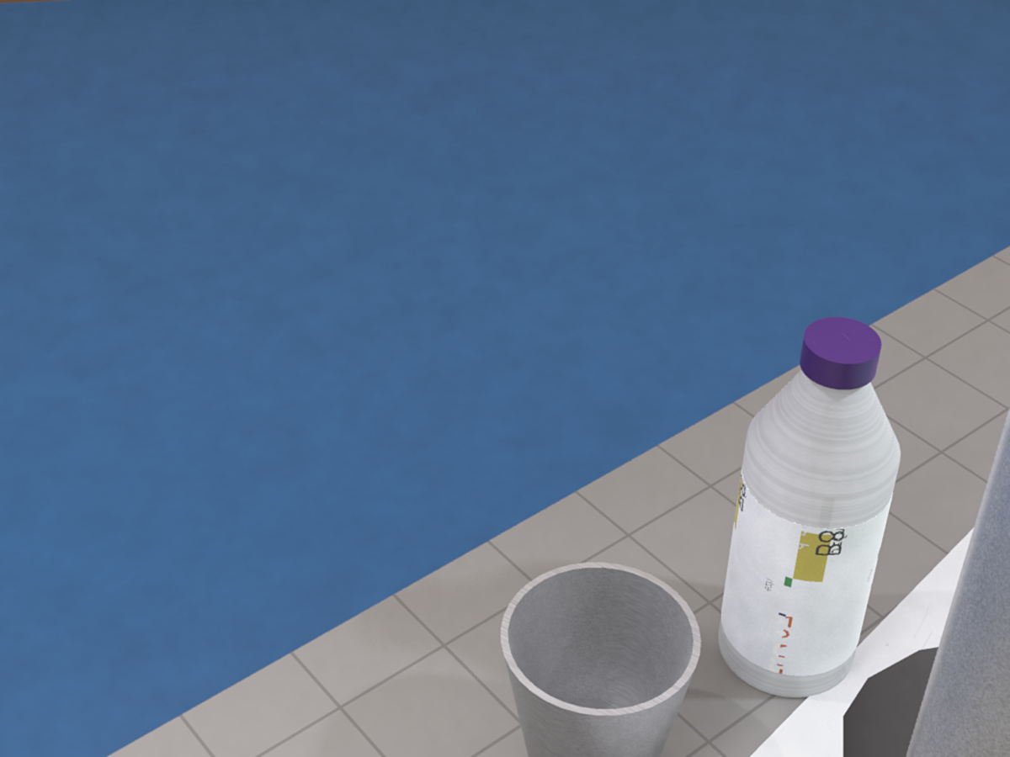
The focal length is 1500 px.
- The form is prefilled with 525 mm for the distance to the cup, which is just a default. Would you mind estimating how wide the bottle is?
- Around 61 mm across.
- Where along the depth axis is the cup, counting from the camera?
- About 659 mm from the camera.
